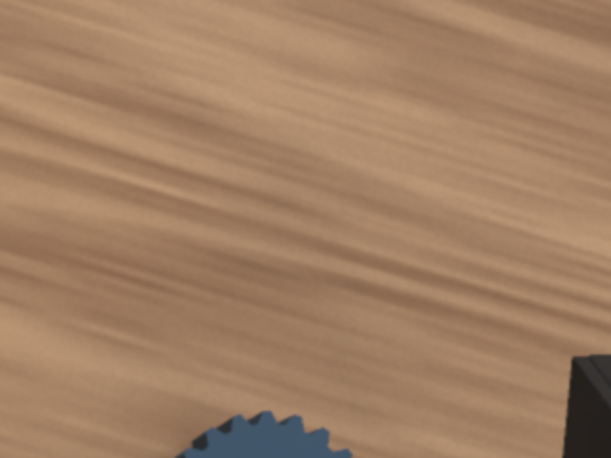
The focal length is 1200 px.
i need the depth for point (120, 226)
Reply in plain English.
0.189 metres or so.
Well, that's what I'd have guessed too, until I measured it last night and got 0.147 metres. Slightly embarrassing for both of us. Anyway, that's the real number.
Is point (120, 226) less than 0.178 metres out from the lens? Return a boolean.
true
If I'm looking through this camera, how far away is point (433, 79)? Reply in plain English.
Depth: 0.159 metres.
